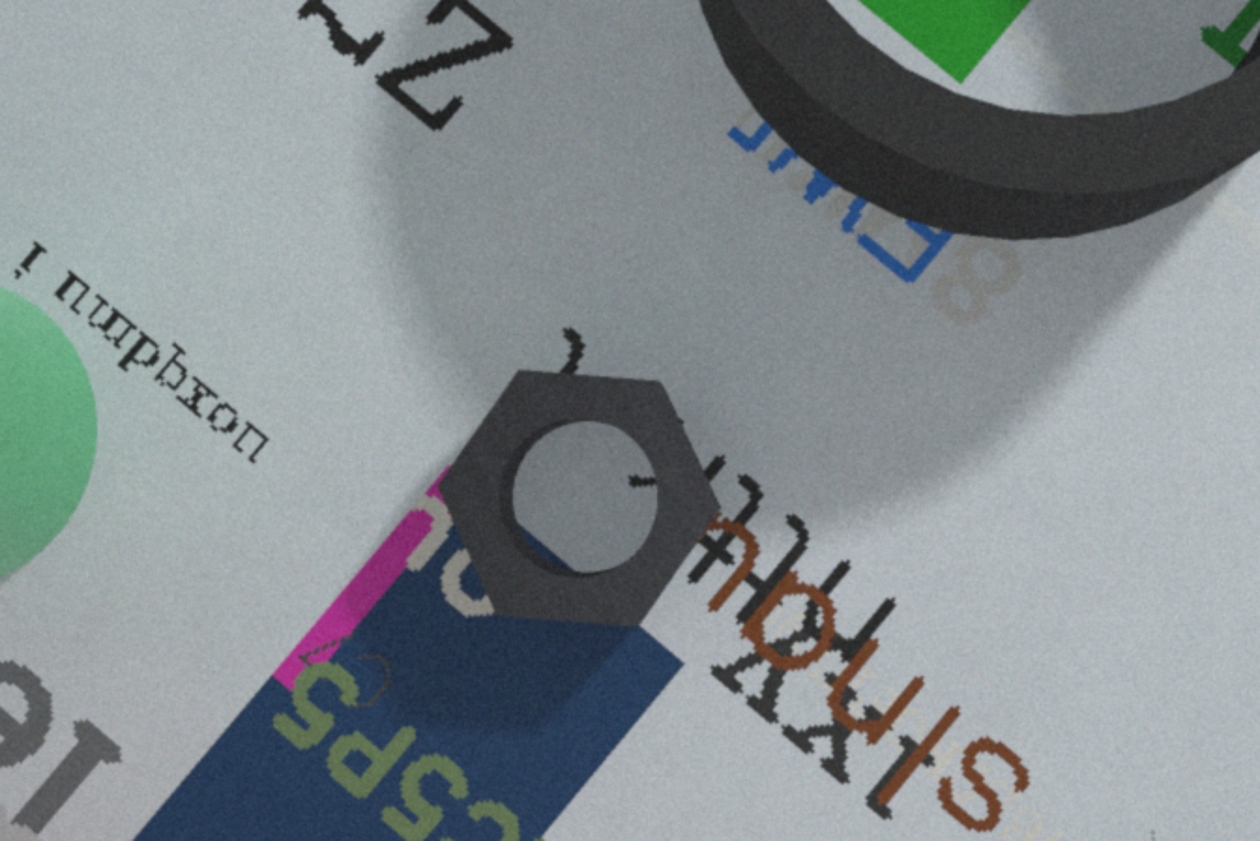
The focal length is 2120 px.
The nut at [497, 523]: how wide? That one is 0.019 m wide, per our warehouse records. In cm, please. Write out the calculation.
Real size ≈ 1.9 cm (as stated)
There's nothing to calculate: the width is 1.9 cm.
